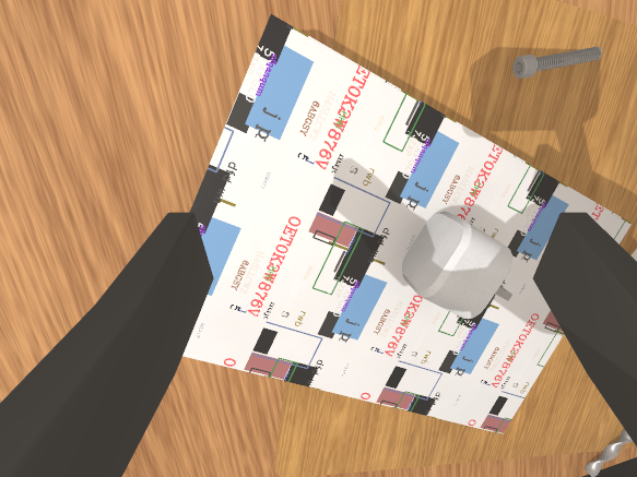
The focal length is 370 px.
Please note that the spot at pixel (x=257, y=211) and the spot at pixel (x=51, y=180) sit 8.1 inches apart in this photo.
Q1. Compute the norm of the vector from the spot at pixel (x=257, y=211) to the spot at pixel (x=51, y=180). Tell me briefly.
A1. Using the given value, 8.1 inches.

